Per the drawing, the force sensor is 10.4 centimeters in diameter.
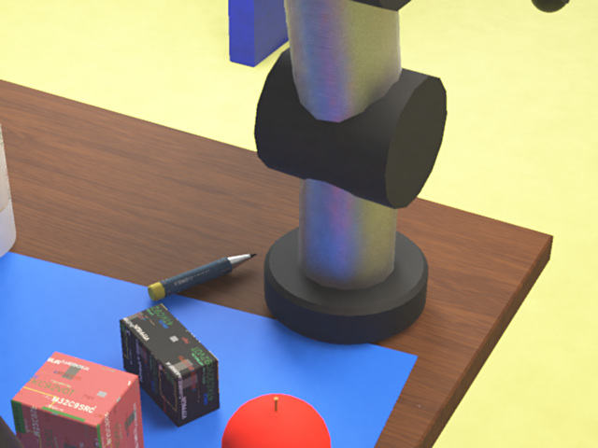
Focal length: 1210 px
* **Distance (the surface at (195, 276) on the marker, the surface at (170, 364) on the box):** 15.4 centimeters
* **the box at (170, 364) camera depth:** 82.5 centimeters
